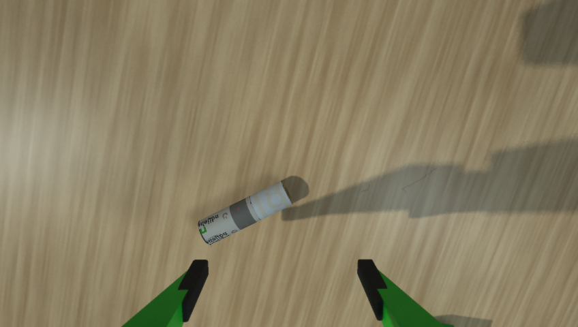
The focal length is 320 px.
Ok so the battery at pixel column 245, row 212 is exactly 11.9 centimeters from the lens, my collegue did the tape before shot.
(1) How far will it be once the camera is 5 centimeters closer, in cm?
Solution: 6.9 centimeters
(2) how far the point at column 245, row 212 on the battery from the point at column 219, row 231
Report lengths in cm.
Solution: 1.2 centimeters
